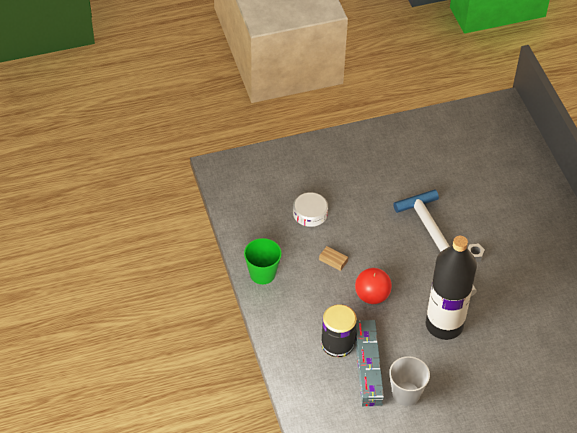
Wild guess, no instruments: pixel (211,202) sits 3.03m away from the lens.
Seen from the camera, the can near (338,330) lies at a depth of 2.96m.
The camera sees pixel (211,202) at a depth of 3.32m.
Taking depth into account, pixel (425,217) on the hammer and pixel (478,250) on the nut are 0.15m apart.
